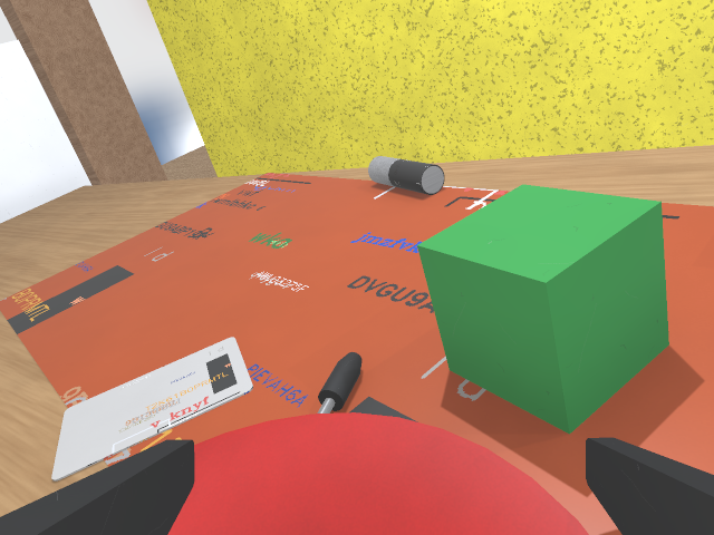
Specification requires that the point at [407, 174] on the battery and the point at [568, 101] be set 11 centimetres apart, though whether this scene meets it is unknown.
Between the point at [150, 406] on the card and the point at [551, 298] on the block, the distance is 18 centimetres.
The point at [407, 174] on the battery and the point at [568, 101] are 31 centimetres apart.
